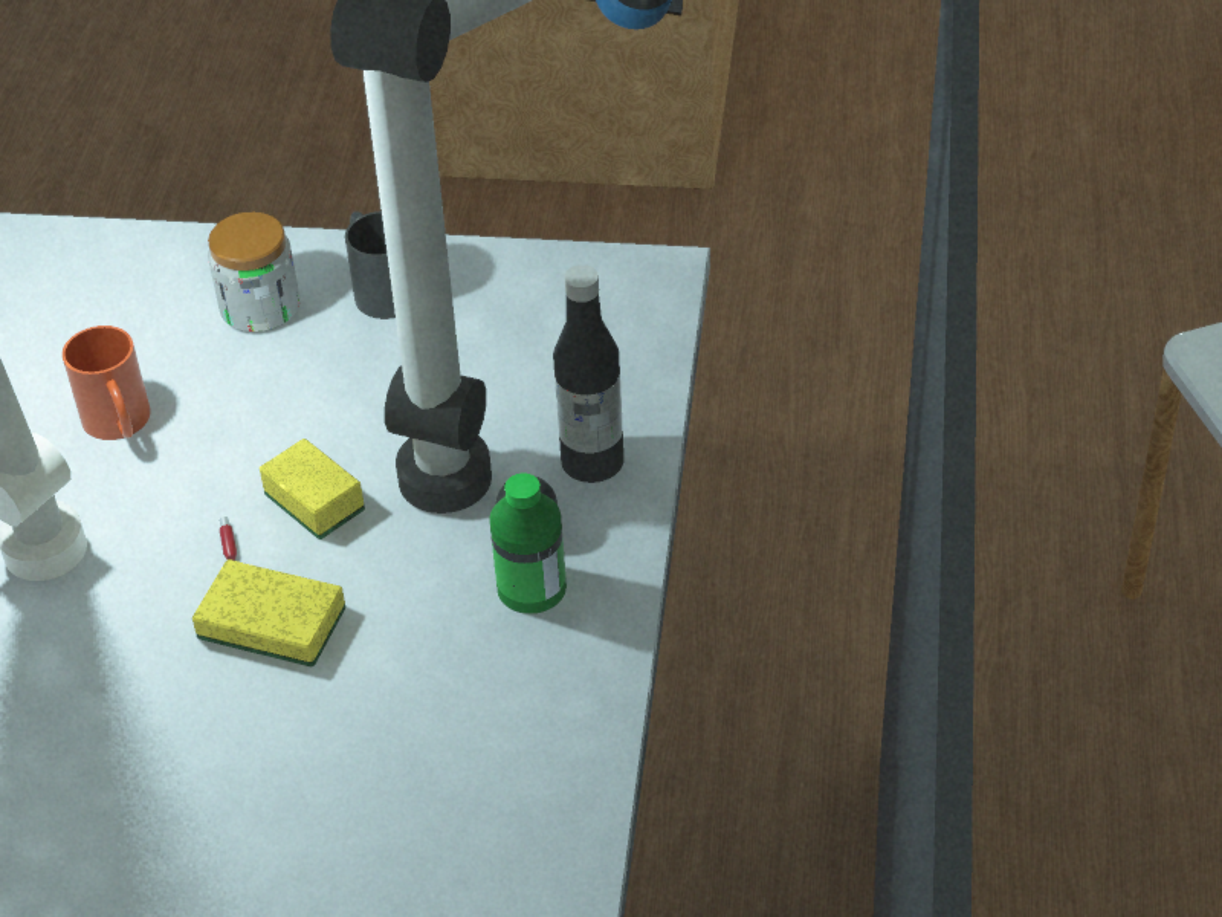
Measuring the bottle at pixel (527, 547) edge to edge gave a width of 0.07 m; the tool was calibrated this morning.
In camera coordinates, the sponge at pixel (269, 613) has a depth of 2.23 m.
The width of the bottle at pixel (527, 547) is 0.07 m.
